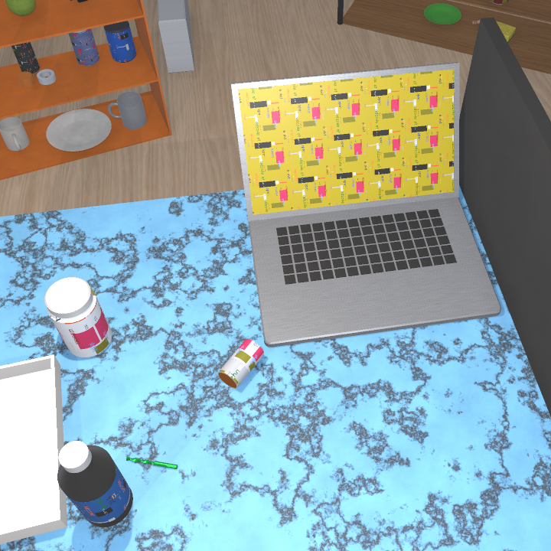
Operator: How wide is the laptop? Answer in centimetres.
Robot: About 34.7 cm
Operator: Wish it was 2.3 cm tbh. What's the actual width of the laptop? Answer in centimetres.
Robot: About 34.7 cm
